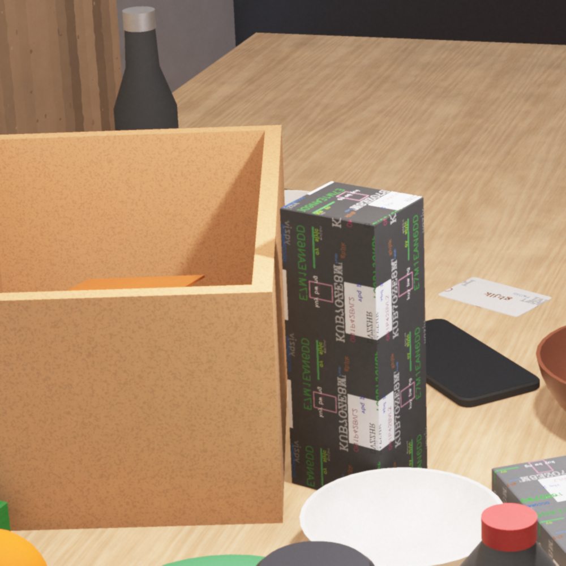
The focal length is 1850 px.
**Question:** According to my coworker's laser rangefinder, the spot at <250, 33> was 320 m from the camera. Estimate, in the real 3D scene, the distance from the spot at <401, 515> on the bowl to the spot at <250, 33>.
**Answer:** approx. 3.57 m

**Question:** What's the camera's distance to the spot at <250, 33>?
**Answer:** Roughly 4.72 m. The 320 m figure must have the wrong number or unit.

